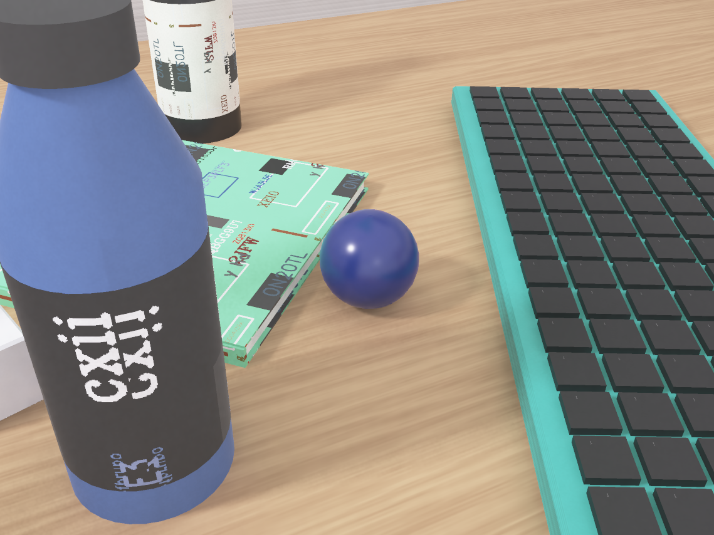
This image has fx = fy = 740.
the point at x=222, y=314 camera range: 0.282 m
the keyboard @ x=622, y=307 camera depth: 0.277 m
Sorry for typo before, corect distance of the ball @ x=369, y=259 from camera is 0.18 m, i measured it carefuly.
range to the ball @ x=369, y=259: 0.18 m
